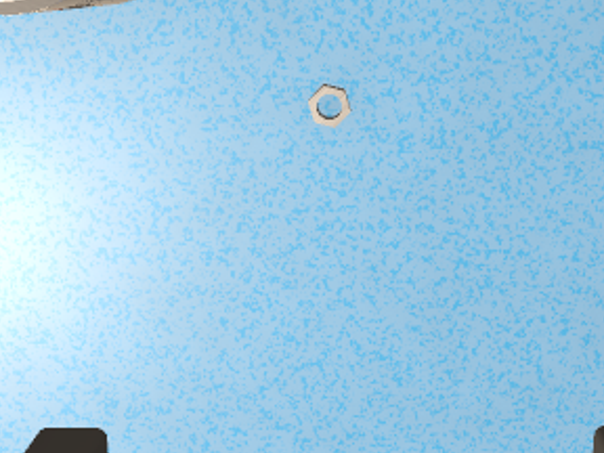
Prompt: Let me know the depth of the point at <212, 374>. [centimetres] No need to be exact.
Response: Roughly 41 centimeters.

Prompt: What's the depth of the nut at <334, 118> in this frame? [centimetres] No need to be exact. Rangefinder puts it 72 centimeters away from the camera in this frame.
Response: It's 72 centimeters, as stated.

